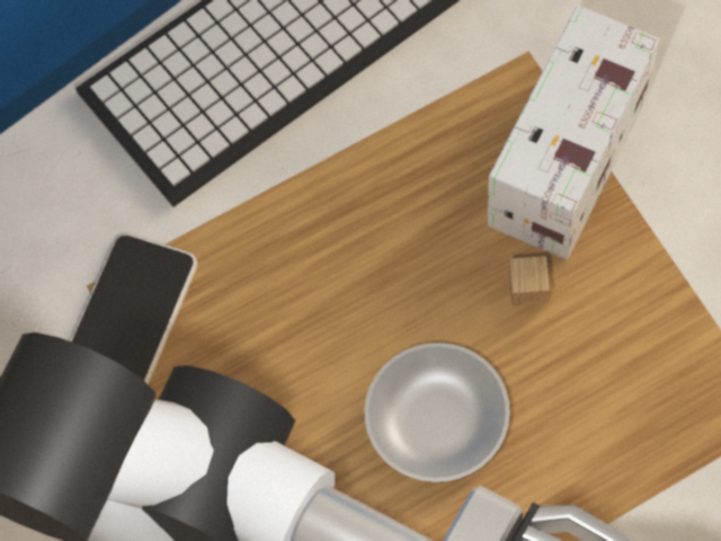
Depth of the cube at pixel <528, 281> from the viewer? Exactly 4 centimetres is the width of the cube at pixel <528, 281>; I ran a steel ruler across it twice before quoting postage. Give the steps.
Actual span = 4.0 cm (as stated)
Endpoints: (510, 282), (548, 279)
Span in pixels = √((548 - 510)² + (282 - 279)²) = 38 px
Focal length ≈ 1850 px
Distance = focal length · actual span / span in pixels = 1850 · 4.0 / 38 = 194.7 cm
